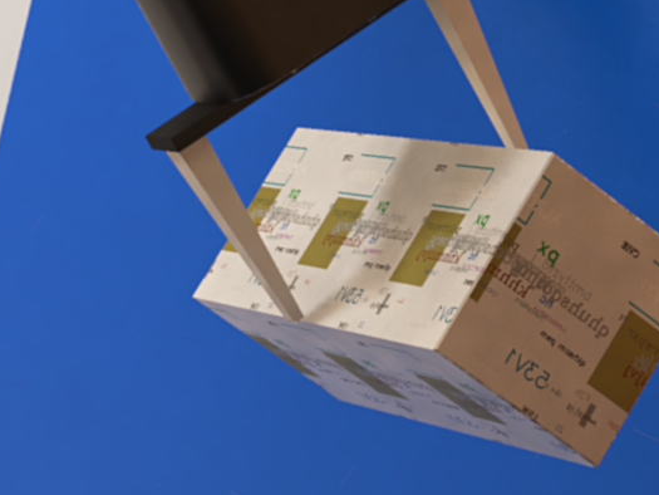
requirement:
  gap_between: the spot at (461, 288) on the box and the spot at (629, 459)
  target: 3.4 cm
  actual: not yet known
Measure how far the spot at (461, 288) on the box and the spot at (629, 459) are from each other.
39.7 cm
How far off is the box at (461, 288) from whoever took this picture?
110.7 cm
